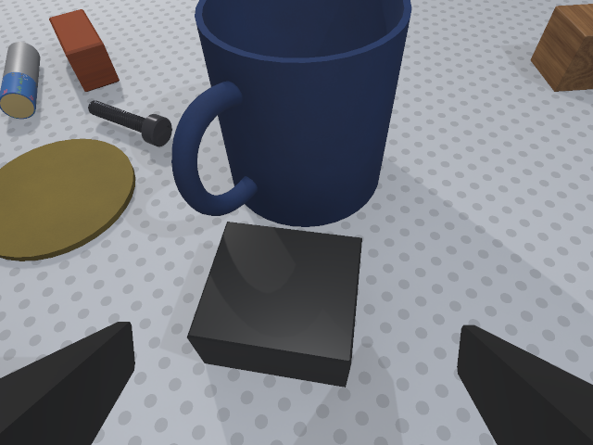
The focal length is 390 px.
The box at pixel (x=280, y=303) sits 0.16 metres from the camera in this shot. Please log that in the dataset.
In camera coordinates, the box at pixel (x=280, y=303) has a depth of 0.16 metres.
